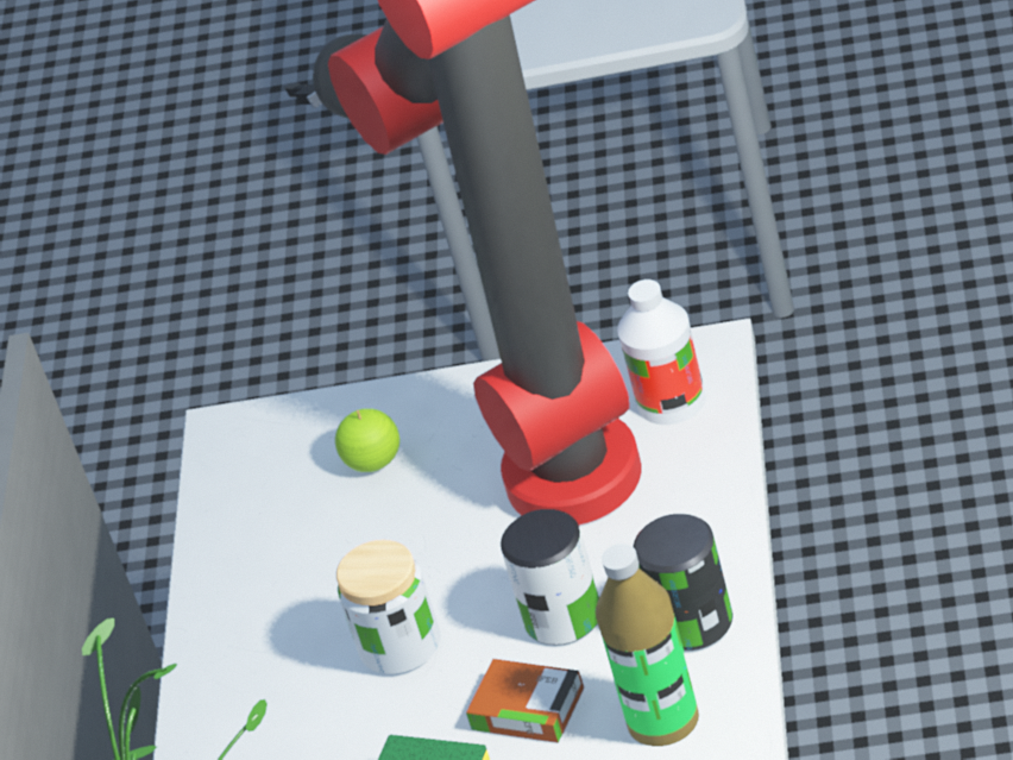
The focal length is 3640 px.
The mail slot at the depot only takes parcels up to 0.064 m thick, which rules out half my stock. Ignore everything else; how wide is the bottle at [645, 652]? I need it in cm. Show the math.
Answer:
Depth ≈ 314.7 cm
Edges: (607, 654), (678, 635)
Span in the image = √((678 - 607)² + (654 - 635)²) = 73 px
Actual span = depth × span in the image / focal length = 314.7 × 73 / 3640 = 6.3 cm
